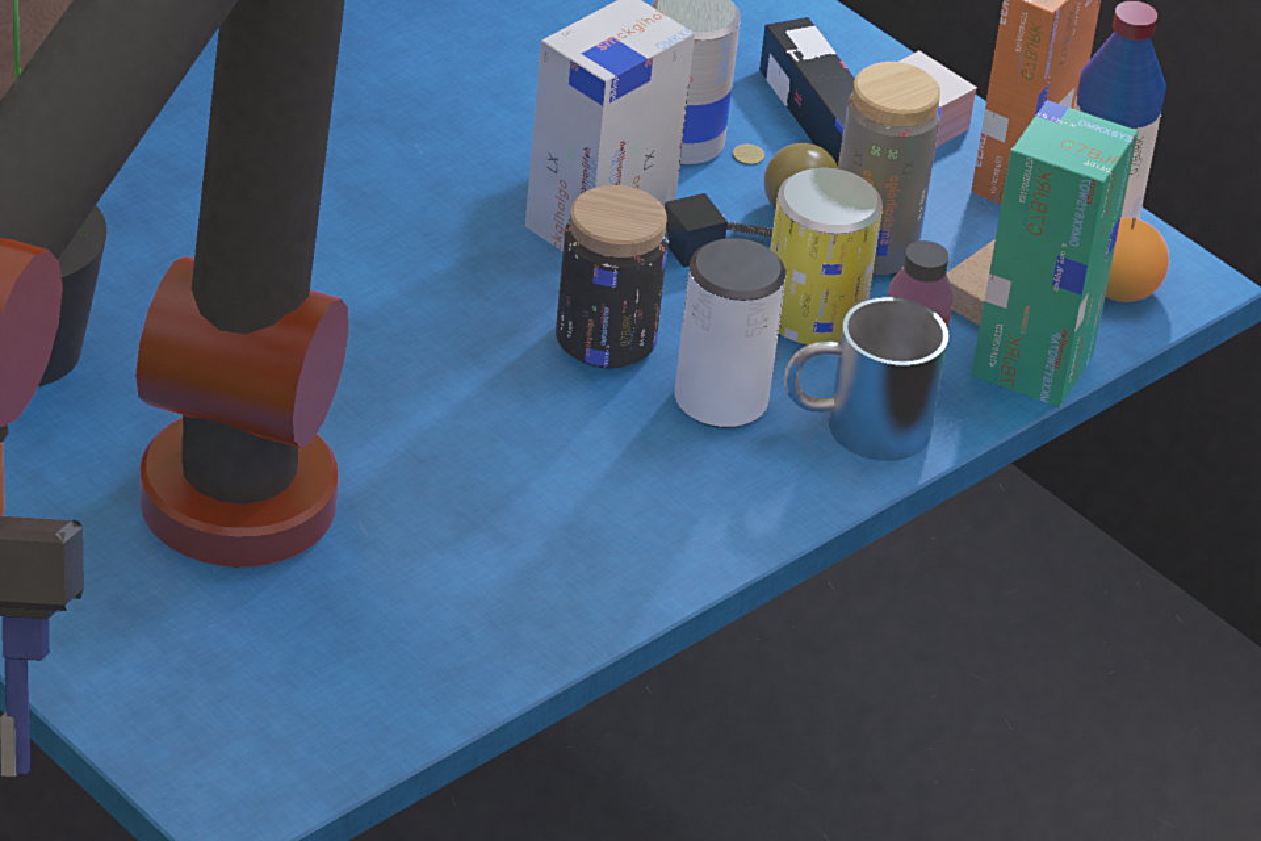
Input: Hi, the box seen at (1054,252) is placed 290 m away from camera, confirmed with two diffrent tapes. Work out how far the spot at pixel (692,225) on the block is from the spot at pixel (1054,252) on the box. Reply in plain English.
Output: Close to 29 centimeters.
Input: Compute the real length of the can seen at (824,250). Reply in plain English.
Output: 12 centimeters or so.
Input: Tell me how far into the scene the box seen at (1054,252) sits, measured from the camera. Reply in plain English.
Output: About 290 centimeters, going by the photo. Is 290 m a typo?
